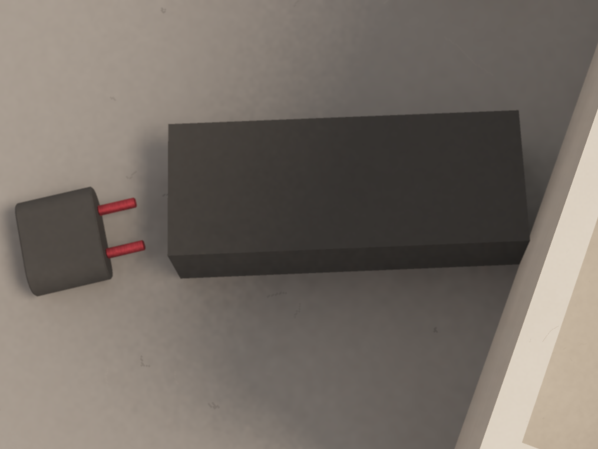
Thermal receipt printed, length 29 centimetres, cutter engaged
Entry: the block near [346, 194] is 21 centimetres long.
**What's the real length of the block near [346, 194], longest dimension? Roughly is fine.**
21 centimetres

